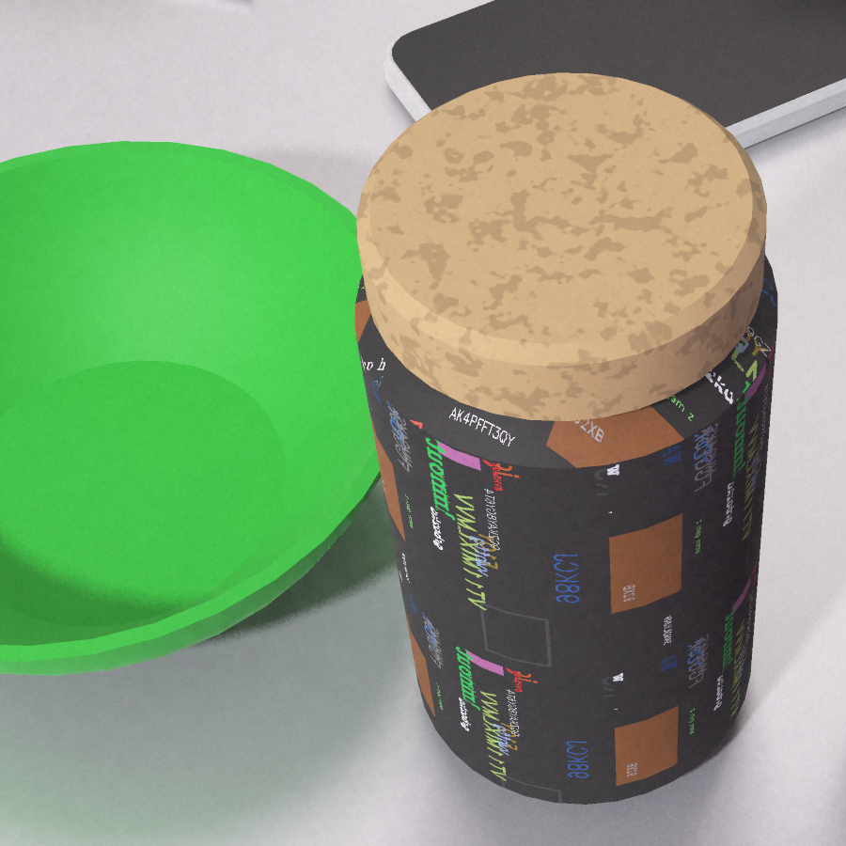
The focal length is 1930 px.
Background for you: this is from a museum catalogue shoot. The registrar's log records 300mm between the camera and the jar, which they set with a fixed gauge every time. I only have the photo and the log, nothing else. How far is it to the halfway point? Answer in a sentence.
Going by the figure you gave, it's 150mm.
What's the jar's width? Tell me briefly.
67mm wide.
